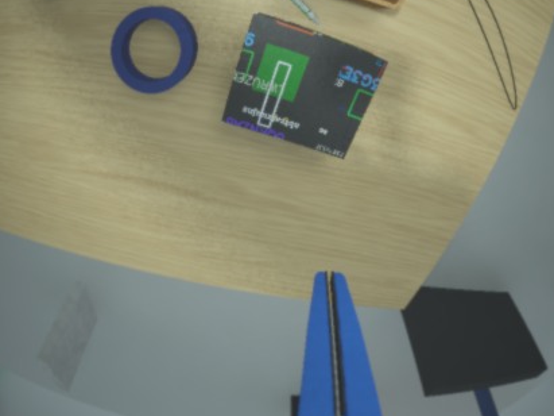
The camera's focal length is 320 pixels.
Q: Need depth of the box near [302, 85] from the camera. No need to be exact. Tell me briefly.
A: Roughly 29 cm.
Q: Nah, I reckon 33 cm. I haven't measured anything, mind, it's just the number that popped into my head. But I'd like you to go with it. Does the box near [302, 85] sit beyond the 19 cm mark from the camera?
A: Yes
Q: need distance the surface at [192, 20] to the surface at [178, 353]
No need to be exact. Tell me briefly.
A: Approximately 220 cm.
